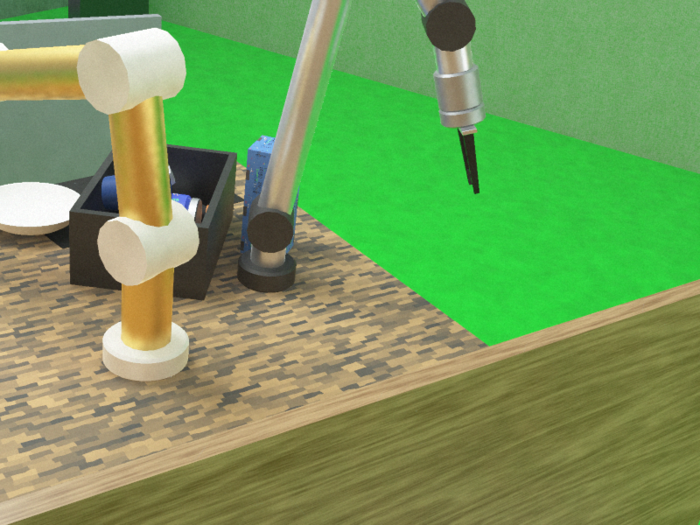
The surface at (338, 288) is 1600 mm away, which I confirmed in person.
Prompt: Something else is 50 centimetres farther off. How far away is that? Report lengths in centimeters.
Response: 210 centimetres

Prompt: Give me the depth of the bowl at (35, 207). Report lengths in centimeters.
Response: 171.1 centimetres

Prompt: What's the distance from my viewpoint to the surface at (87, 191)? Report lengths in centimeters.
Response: 152.2 centimetres

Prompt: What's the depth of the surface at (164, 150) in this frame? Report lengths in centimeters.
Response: 122.1 centimetres

